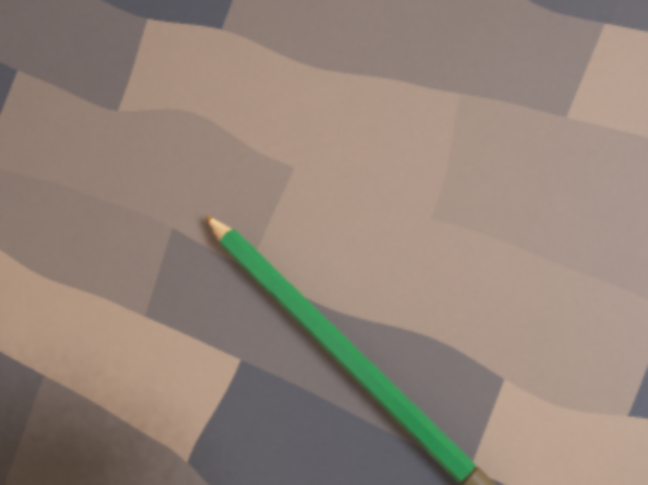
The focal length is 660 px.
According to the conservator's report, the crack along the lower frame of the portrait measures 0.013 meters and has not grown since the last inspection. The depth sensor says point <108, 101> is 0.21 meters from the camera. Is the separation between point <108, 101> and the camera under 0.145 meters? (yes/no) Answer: No.
